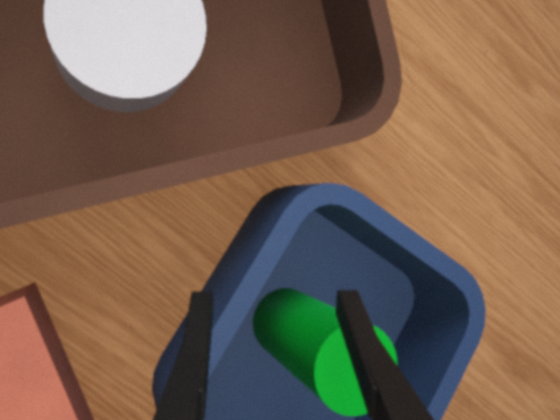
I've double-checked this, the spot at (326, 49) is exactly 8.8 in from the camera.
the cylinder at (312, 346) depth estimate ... 6.3 in
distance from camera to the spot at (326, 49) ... 8.8 in
